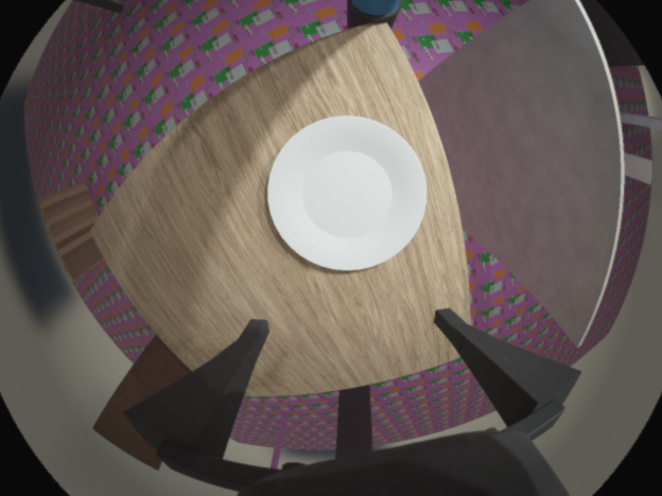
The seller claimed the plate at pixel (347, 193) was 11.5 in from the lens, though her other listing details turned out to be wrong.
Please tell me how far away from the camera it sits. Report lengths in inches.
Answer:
14.3 in
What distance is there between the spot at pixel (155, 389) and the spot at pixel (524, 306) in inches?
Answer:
143.7 in
